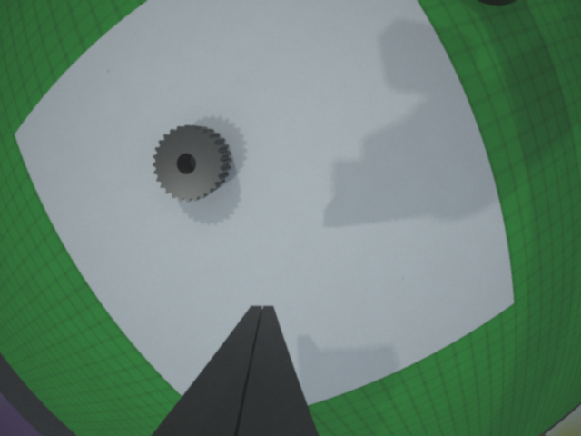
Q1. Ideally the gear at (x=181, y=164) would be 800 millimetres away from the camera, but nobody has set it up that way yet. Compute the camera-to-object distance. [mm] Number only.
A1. 146

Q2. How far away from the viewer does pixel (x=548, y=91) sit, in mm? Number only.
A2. 140

